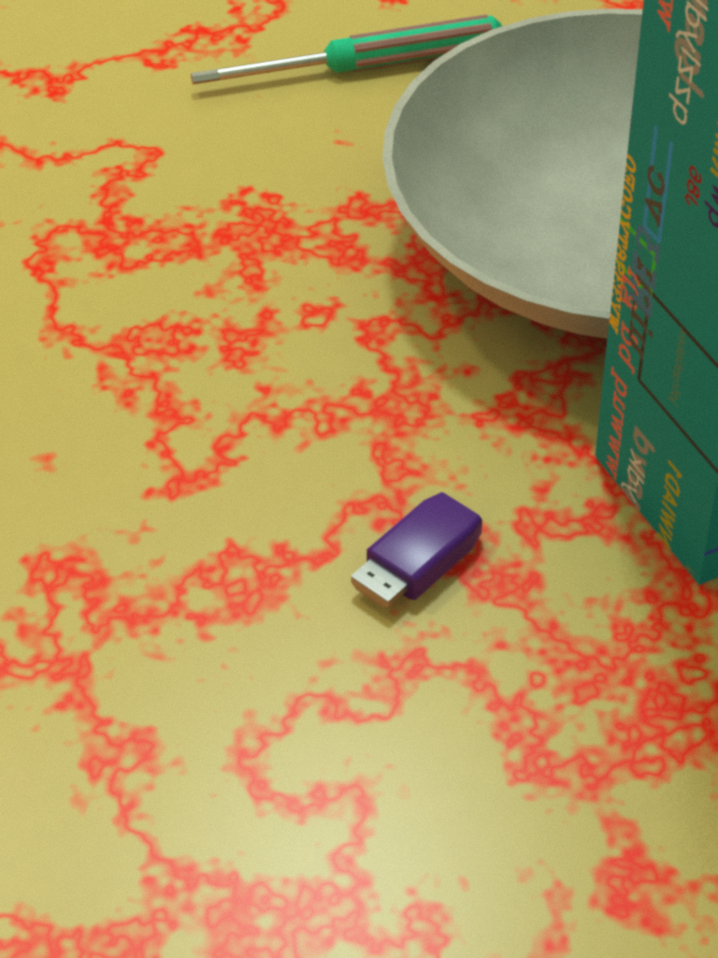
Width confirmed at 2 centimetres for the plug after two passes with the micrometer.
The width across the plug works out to 2 centimetres.
